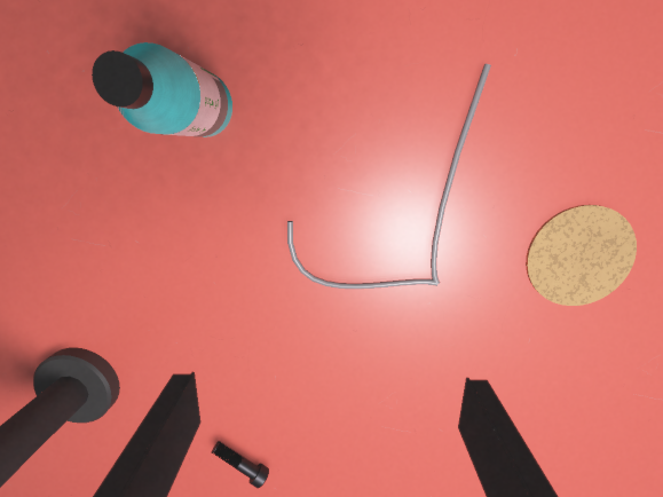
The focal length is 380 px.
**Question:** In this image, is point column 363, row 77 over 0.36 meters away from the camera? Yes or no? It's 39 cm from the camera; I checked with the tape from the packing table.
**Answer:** yes

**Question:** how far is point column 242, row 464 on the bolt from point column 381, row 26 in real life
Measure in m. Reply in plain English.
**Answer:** Straight line: 0.539 meters.

